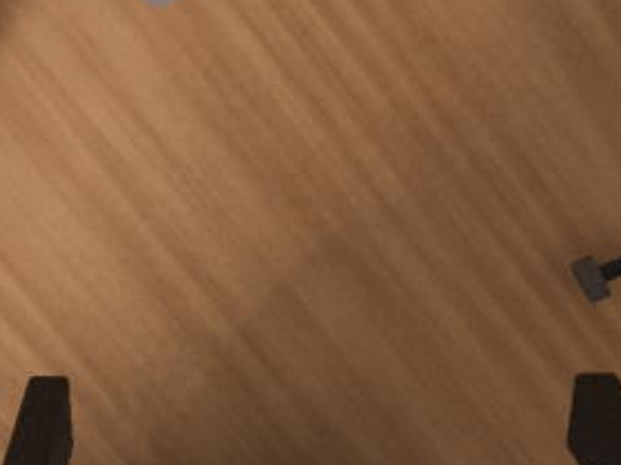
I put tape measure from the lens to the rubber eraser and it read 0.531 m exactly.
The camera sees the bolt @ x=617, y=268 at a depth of 0.215 m.
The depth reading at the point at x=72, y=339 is 0.218 m.
